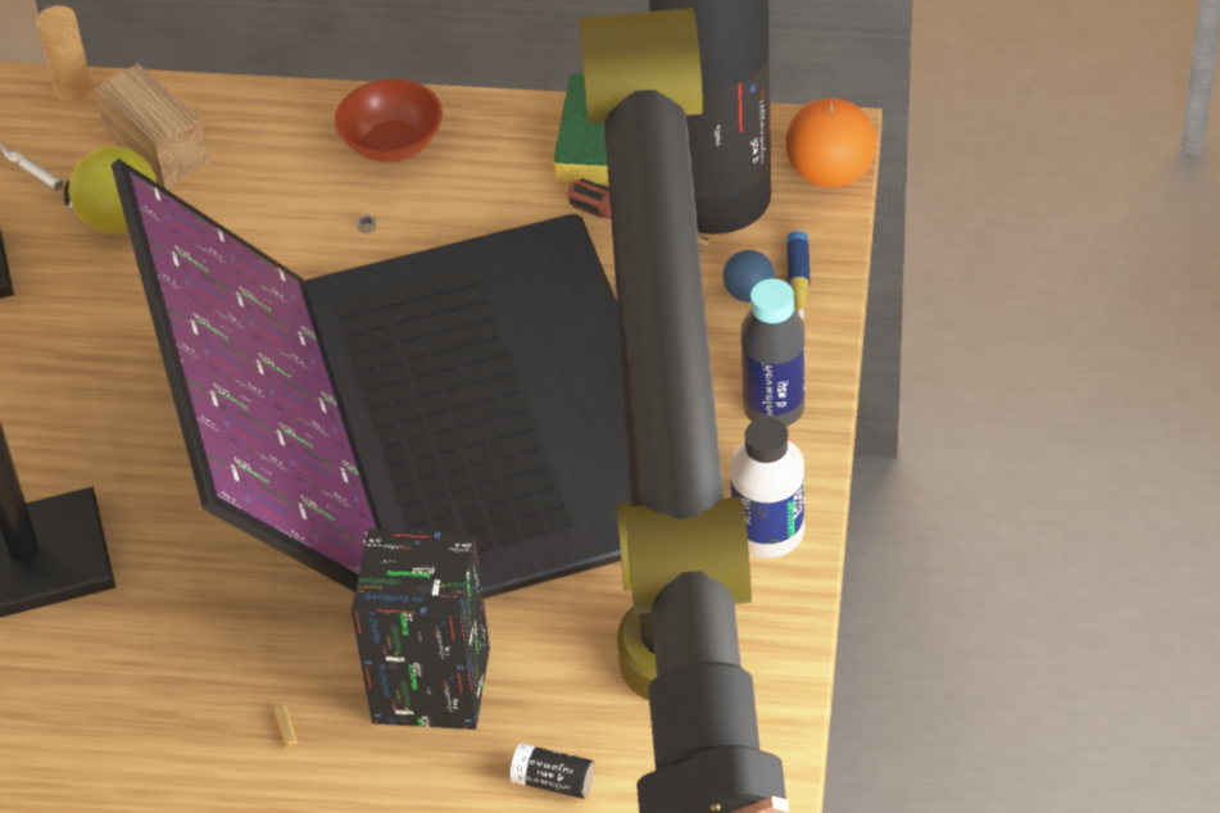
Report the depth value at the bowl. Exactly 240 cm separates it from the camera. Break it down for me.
Distance ≈ 240.0 cm, as given
There's nothing to calculate: the depth is 240.0 cm.
